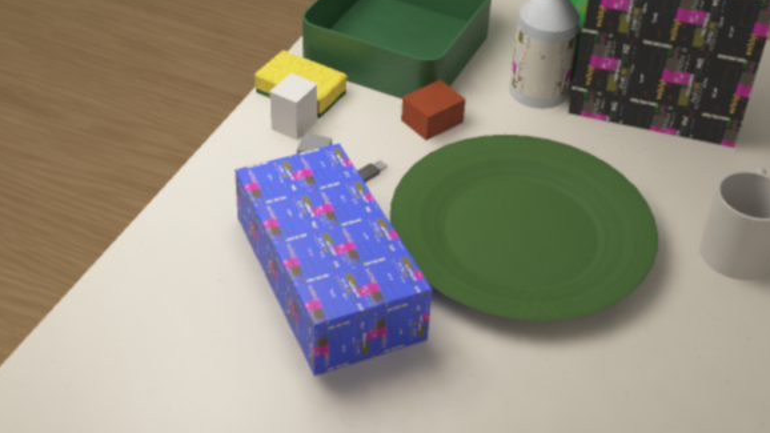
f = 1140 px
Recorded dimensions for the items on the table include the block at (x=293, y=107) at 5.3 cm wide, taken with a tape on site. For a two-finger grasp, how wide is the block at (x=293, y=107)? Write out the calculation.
Physical size ≈ 5.3 cm (given)
There's nothing to calculate: the width is 5.3 cm.
